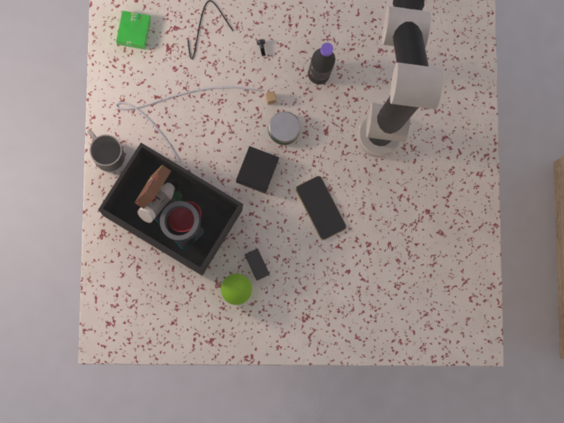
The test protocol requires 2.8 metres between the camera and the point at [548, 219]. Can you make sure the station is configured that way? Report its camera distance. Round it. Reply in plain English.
The point at [548, 219] sits 3.5 metres from the camera.
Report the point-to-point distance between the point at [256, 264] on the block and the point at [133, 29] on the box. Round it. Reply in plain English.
Taking depth into account, the point at [256, 264] on the block and the point at [133, 29] on the box are 0.7 metres apart.
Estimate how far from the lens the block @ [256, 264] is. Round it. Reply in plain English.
The scene depth at the block @ [256, 264] is 2.7 metres.
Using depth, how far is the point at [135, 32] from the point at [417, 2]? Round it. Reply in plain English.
Measured in 3D, the distance from the point at [135, 32] to the point at [417, 2] is 0.8 metres.
